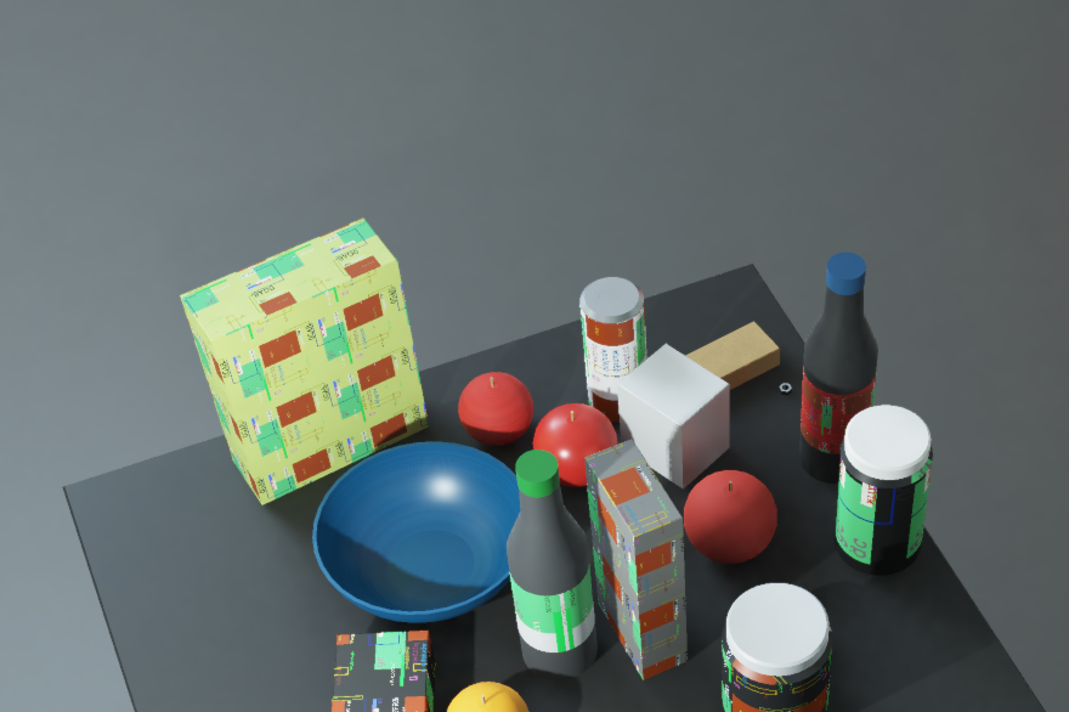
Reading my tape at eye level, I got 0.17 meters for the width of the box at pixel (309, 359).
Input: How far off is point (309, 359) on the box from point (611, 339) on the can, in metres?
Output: approximately 0.25 meters
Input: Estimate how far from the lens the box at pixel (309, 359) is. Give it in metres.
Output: approximately 1.58 meters
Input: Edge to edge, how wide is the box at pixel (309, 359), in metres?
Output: 0.17 meters
